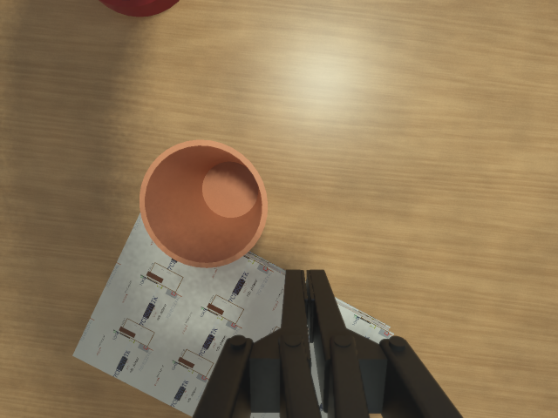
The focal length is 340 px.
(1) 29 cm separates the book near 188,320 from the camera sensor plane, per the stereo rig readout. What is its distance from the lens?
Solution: It's 29 cm, as stated.
